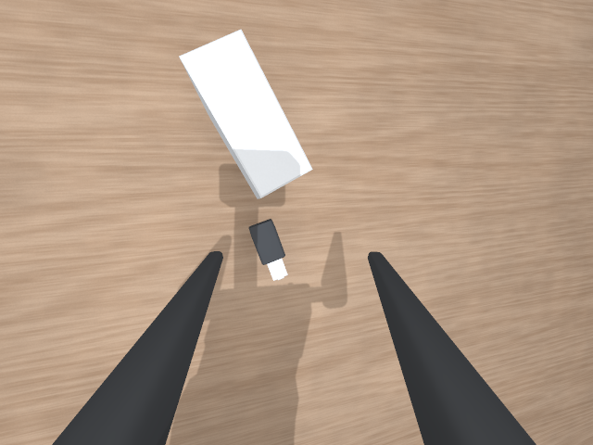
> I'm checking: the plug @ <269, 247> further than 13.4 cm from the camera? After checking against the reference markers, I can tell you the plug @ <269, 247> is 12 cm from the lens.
No.
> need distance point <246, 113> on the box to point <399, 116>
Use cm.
Approximately 11.4 cm.
